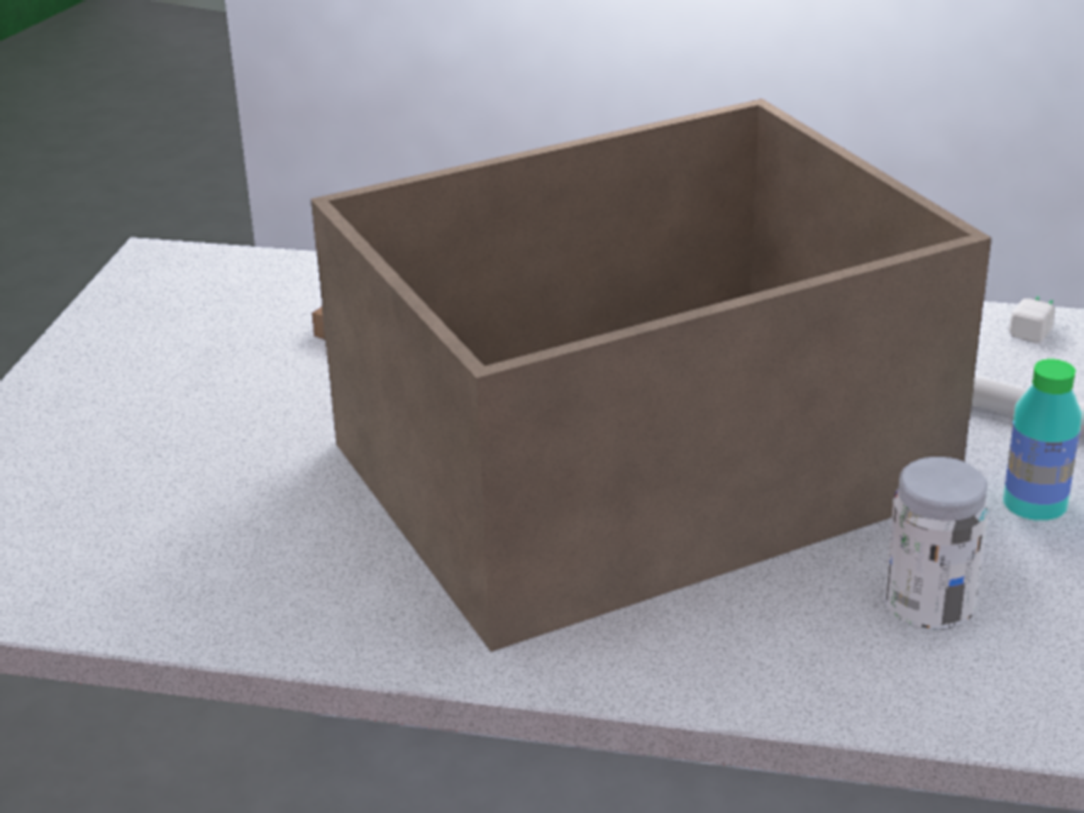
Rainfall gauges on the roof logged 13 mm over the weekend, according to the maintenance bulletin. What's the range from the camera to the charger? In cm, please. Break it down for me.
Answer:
True size: about 3.5 cm
Edge pixels: (1012, 313), (1051, 323)
Size in the image = sqrt((1051 - 1012)^2 + (323 - 313)^2) = 40 px
Focal length: about 1770 px
Distance from the camera = focal length * true size / size in the image = 1770 * 3.5 / 40 = 154.9 cm
